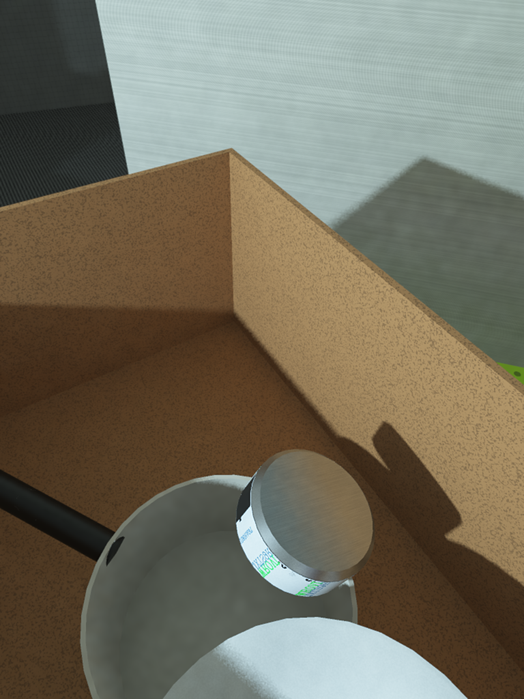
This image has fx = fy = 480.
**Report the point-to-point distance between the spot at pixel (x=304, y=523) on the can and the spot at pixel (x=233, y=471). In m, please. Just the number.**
0.188

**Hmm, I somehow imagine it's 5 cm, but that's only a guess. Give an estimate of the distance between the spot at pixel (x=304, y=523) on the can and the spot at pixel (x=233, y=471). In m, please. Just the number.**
0.188

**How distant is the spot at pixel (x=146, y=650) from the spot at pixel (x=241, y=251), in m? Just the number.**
0.363

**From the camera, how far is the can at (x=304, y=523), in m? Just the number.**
0.287

